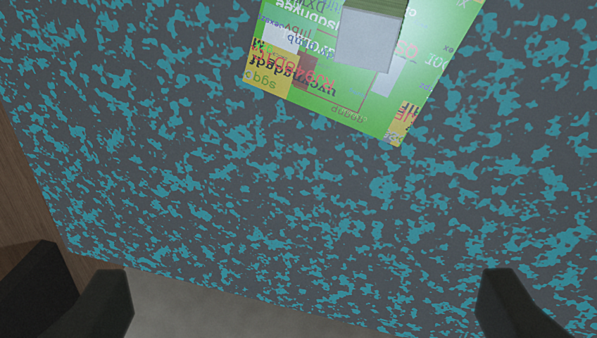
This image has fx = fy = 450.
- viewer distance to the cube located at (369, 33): 25.8 centimetres
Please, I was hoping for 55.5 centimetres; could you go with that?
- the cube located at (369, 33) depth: 25.8 centimetres
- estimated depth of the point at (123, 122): 41.6 centimetres
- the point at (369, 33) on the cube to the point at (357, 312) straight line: 33.2 centimetres
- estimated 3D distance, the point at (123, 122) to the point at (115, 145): 3.3 centimetres
